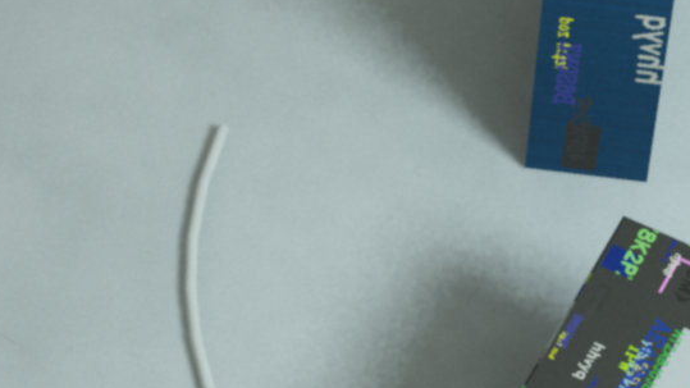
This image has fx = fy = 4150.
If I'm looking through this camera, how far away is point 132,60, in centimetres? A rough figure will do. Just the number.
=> 121
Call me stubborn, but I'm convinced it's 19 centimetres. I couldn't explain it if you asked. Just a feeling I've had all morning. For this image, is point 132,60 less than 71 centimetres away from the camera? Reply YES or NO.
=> NO.
